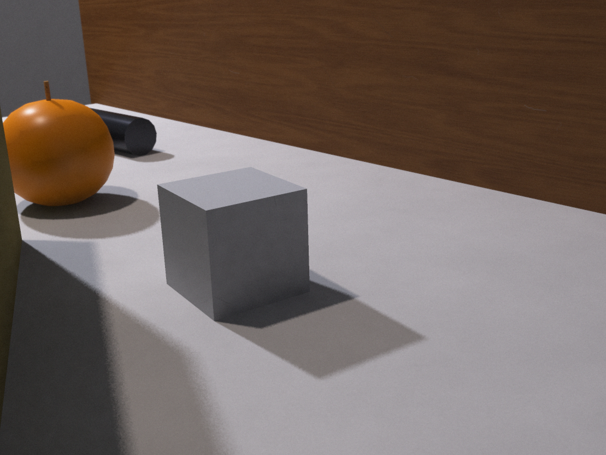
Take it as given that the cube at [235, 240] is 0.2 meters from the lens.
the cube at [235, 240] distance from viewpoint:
0.2 meters
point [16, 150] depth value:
0.29 meters
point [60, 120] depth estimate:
0.29 meters
